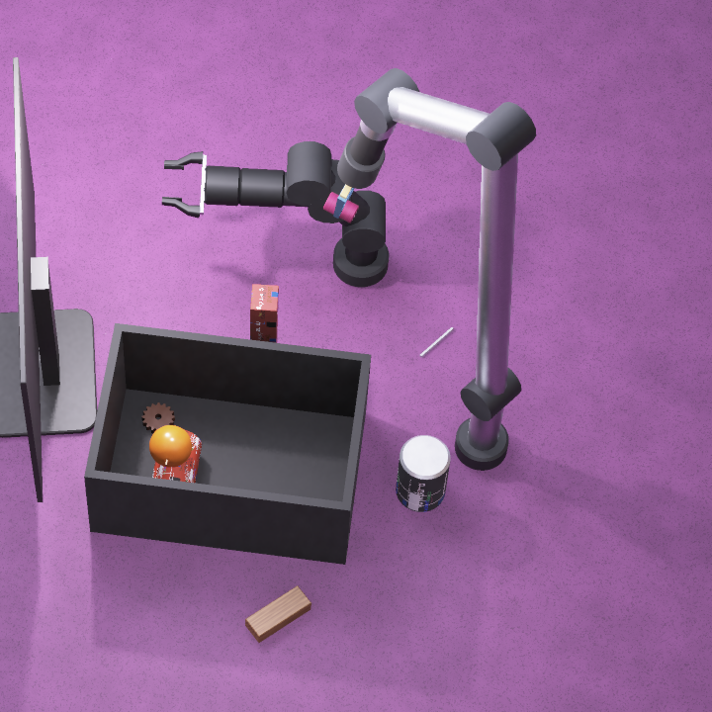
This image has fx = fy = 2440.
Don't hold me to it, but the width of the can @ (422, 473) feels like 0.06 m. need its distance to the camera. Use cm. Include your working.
Real size ≈ 7.3 cm
Edges: (397, 470), (447, 476)
Size in the image = √((447 - 397)² + (476 - 470)²) = 50 px
Depth = focal length × real size / size in the image = 2440 × 7.3 / 50 = 356.2 cm
